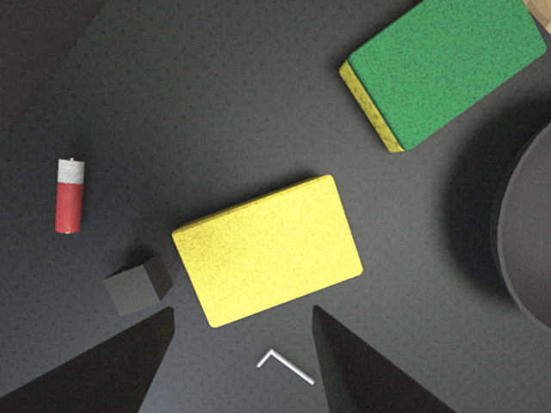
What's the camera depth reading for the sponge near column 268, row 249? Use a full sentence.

Seen from the camera, the sponge near column 268, row 249 lies at a depth of 181 mm.

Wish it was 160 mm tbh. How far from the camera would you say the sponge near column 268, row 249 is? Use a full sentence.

Seen from the camera, the sponge near column 268, row 249 lies at a depth of 181 mm.

